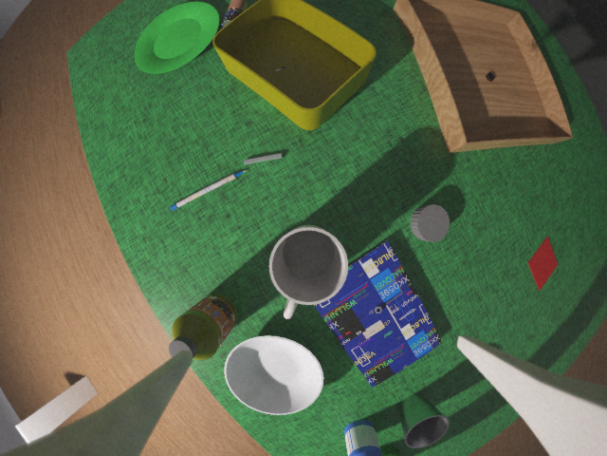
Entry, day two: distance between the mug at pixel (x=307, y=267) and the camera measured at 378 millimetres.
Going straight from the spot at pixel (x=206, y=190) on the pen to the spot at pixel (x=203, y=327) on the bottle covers 199 millimetres.
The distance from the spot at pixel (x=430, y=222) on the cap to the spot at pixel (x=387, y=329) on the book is 172 millimetres.
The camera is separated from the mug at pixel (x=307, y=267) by 378 millimetres.
